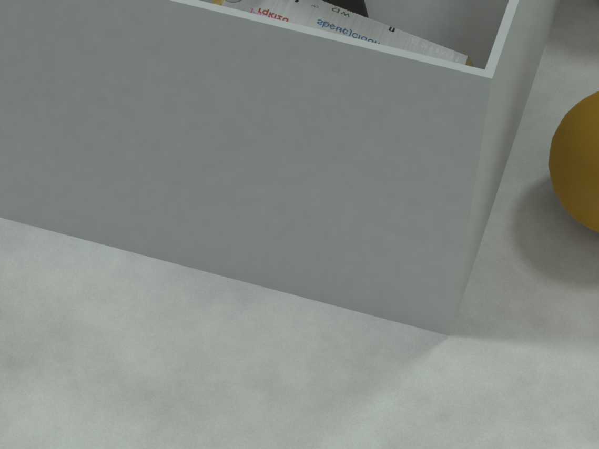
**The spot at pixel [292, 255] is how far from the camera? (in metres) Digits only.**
1.017

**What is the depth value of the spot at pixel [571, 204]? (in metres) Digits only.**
1.045

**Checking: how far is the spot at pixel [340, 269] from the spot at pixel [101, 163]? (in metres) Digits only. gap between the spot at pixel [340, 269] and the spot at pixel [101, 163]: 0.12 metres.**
0.12

